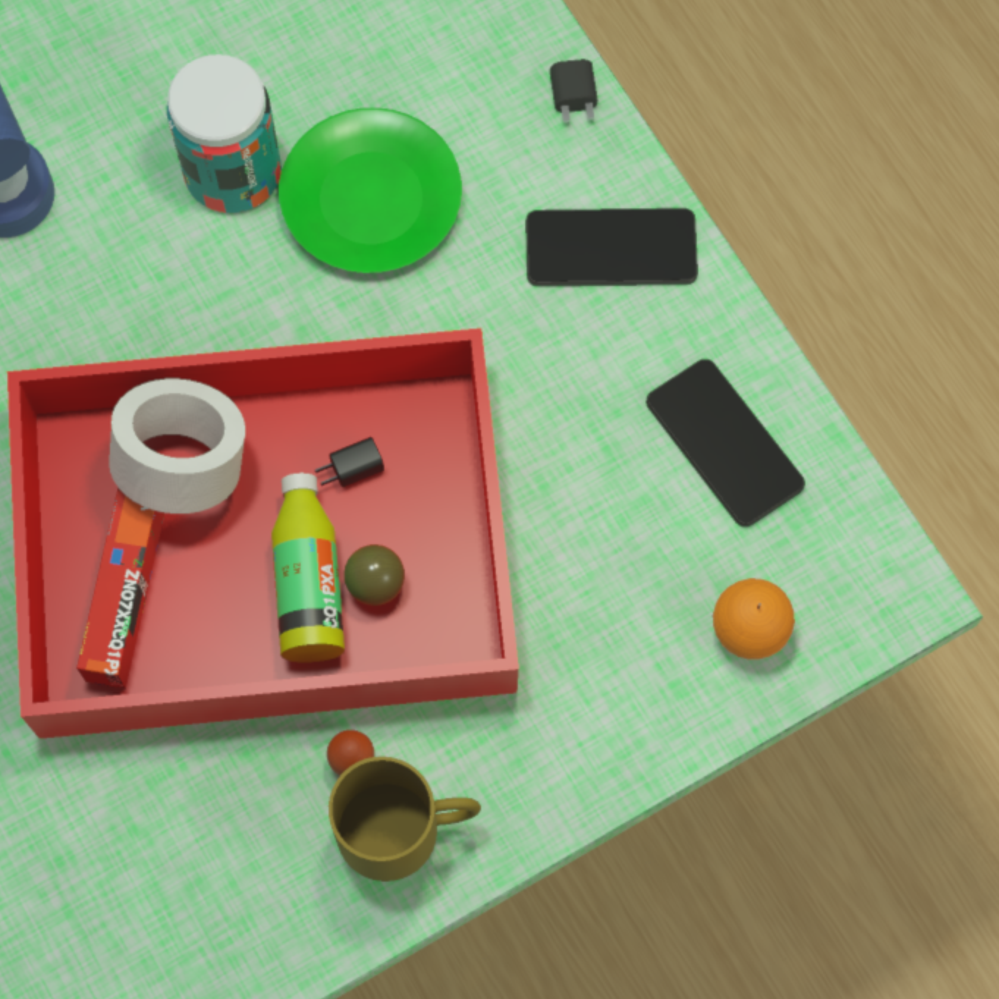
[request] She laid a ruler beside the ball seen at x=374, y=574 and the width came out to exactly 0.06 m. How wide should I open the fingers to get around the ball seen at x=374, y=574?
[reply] The answer is 0.06 m.
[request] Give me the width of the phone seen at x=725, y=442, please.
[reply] 0.09 m
